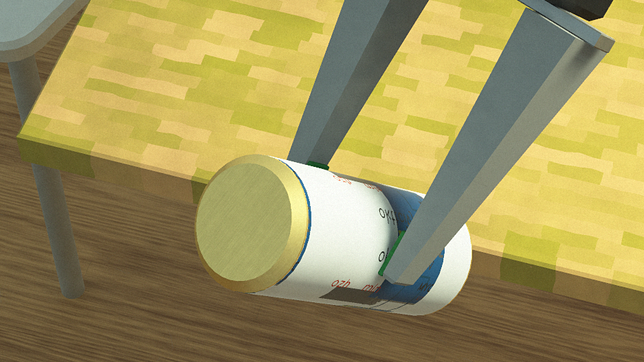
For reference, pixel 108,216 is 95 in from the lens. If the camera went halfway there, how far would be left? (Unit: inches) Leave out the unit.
47.5
